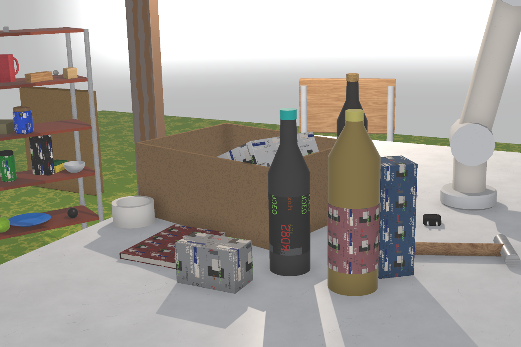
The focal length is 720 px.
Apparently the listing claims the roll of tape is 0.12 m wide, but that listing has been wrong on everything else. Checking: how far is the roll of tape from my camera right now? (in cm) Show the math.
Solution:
Real size ≈ 9.1 cm
Opposite edges: (112, 213), (154, 210)
Size in pixels = √((154 − 112)² + (213 − 210)²) = 42 px
Distance = focal length × real size / size in pixels = 720 × 9.1 / 42 = 156.0 cm
